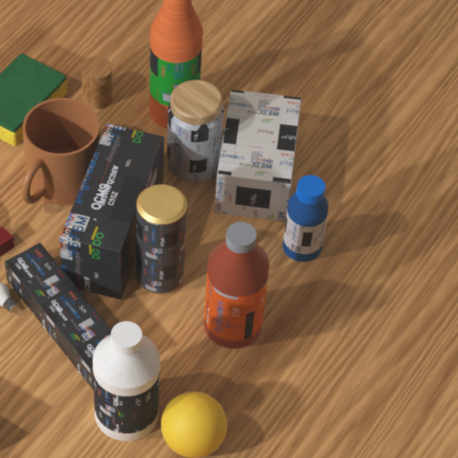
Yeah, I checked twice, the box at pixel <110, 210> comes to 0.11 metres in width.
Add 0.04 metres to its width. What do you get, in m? 0.15
